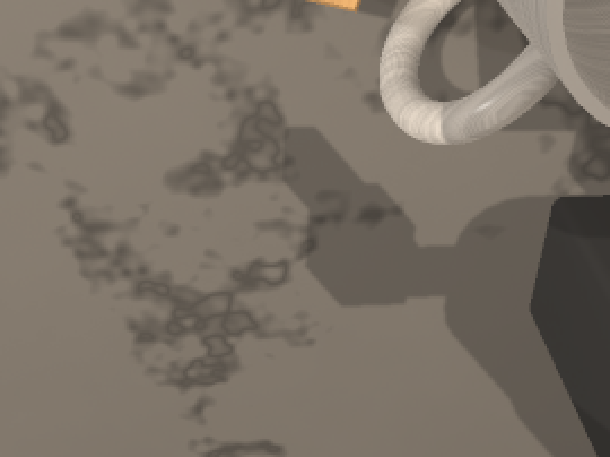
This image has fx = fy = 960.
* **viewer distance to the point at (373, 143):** 31 cm
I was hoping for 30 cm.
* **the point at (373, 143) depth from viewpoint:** 31 cm
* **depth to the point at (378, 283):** 35 cm
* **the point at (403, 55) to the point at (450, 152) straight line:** 8 cm
